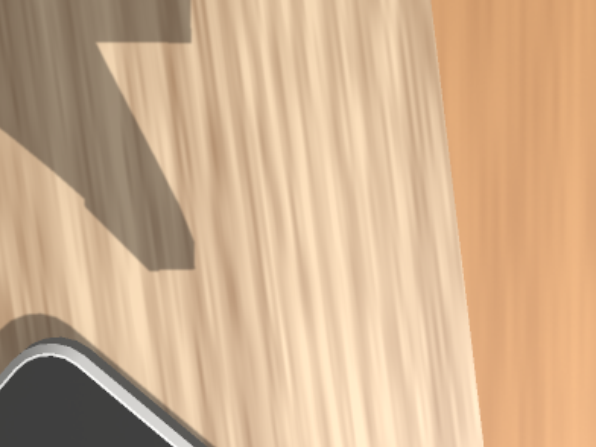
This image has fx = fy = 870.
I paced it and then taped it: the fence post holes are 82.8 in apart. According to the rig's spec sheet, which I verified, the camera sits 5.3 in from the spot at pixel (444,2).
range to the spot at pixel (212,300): 5.5 in
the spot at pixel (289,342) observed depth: 5.5 in
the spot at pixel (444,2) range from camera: 5.3 in
